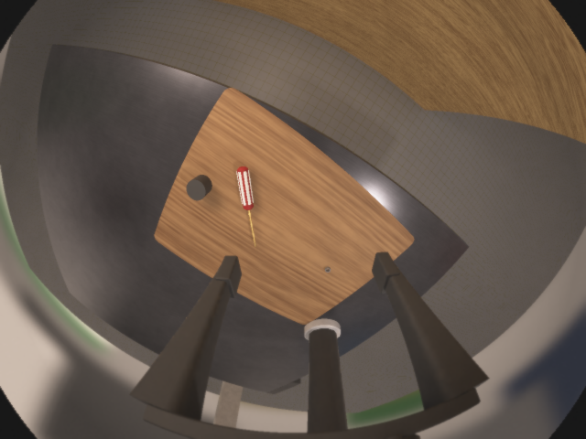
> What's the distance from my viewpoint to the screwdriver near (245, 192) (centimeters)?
29.2 cm
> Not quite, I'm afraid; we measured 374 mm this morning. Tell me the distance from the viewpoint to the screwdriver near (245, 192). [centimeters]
37.4 cm
